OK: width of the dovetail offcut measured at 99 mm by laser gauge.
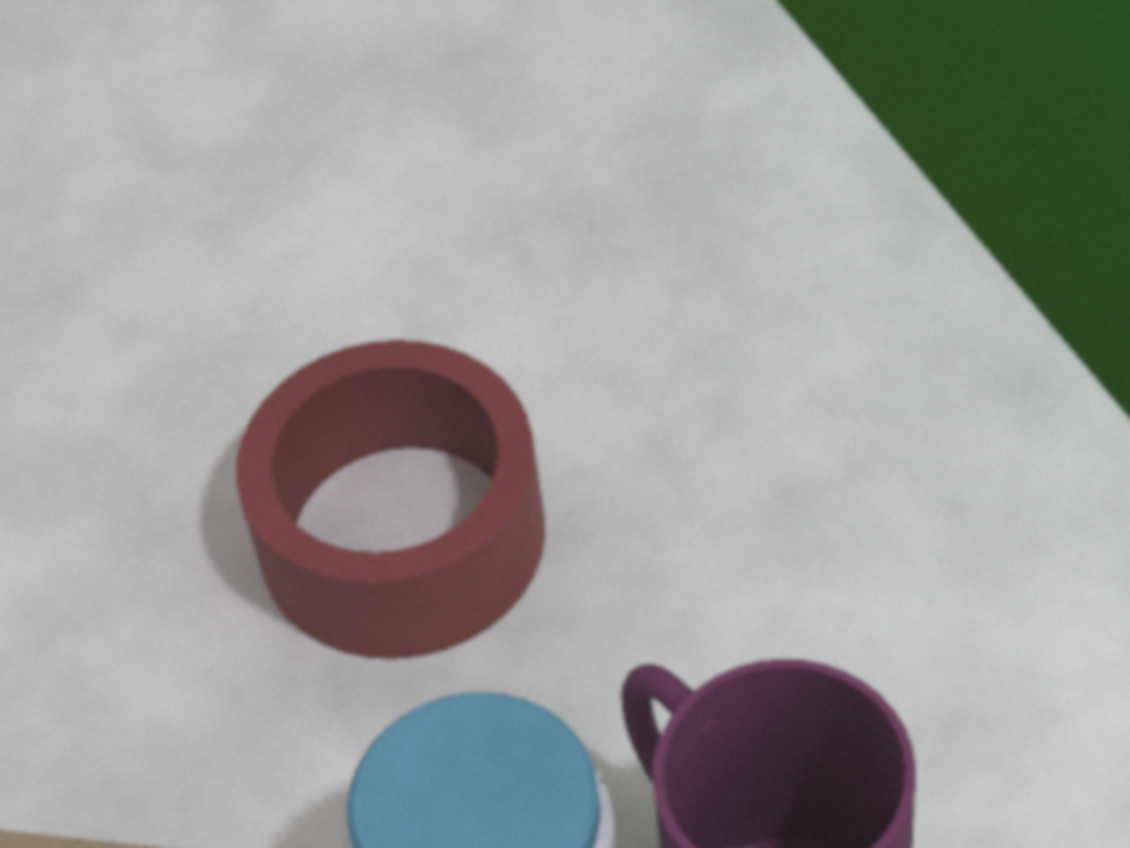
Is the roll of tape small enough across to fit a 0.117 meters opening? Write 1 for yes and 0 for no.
1
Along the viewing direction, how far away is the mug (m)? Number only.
0.886
